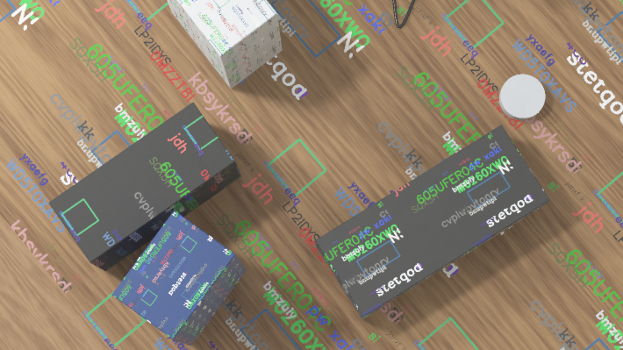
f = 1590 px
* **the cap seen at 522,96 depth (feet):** 4.9
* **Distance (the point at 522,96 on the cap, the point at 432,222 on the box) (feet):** 0.5
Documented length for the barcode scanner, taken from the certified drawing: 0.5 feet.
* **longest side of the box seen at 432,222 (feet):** 0.7
